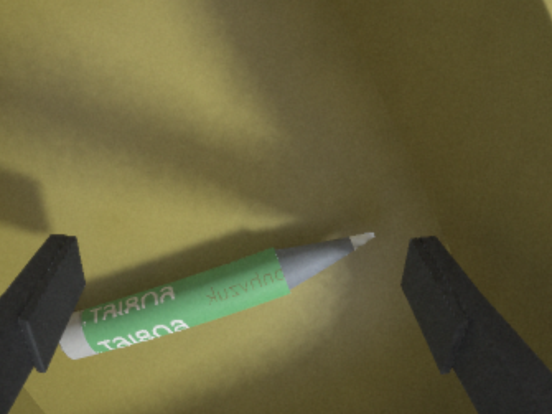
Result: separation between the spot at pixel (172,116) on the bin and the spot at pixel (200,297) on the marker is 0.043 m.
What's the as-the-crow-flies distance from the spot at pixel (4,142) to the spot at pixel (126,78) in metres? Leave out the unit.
0.037
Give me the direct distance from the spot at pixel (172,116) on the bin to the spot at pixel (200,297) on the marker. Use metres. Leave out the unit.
0.043
